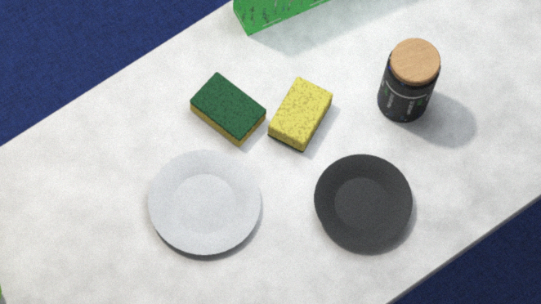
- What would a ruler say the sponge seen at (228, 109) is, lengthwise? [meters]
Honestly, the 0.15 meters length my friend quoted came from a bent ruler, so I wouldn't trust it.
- about 0.11 meters
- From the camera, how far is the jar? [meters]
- about 1.9 meters
